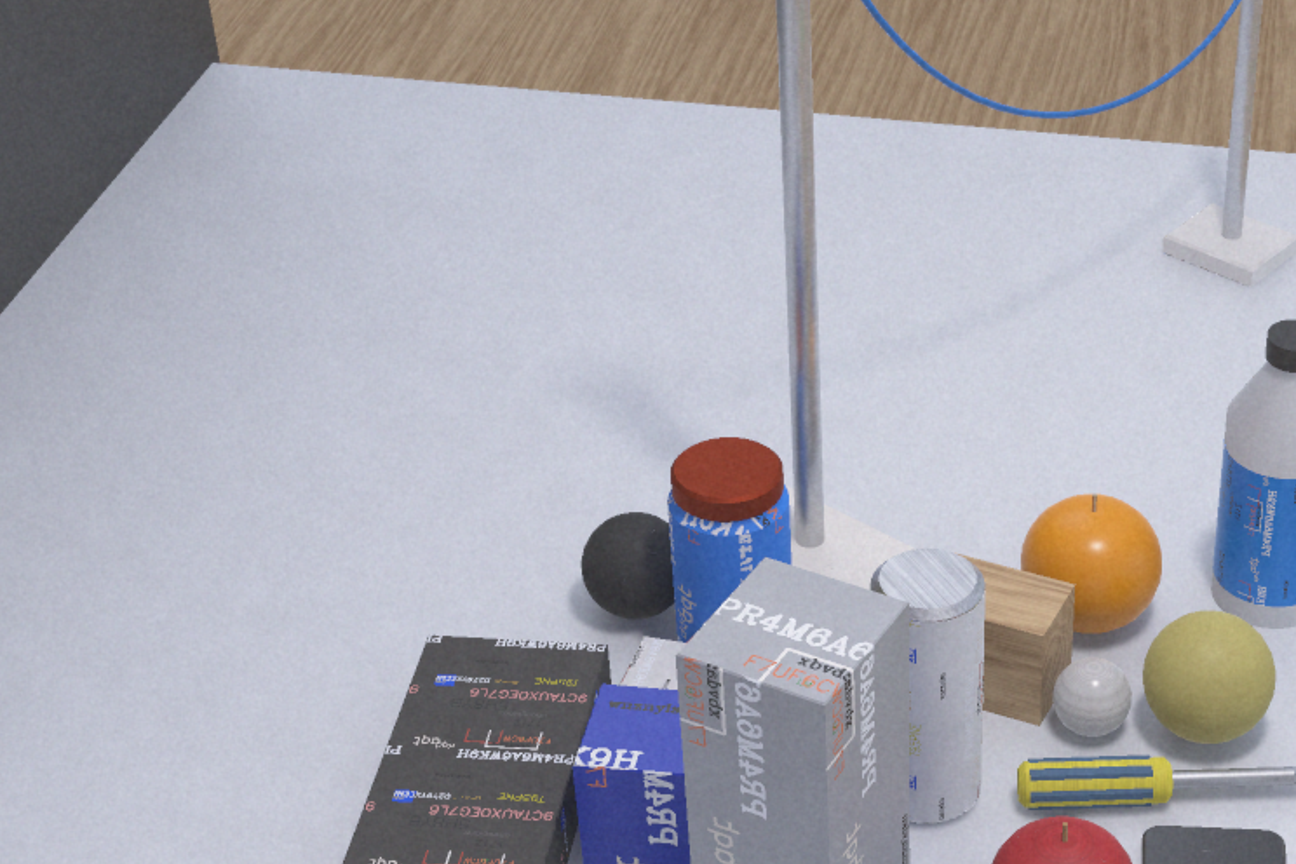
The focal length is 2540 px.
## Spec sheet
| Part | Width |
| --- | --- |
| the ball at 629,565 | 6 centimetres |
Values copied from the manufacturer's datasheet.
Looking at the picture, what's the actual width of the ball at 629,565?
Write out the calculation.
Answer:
True size ≈ 6.0 cm (from the question)
So the width is 6.0 cm.
